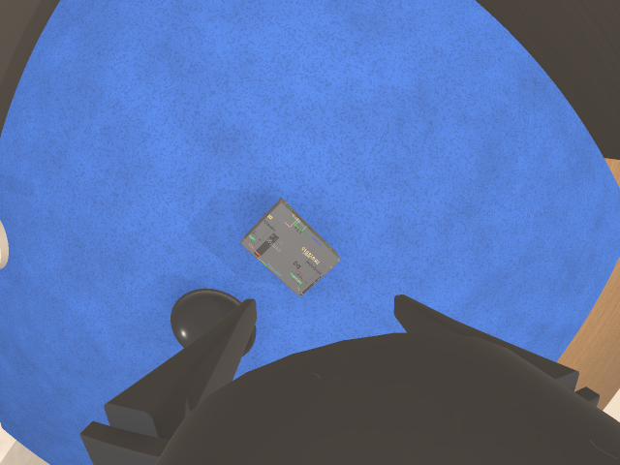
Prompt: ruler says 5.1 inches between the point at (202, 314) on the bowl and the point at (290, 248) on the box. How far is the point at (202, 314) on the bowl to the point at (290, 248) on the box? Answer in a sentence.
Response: The direct distance between the point at (202, 314) on the bowl and the point at (290, 248) on the box works out to 5.1 inches.

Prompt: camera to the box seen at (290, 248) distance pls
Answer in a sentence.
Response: Relative to the camera, the box seen at (290, 248) sits at a depth of 10.8 inches.

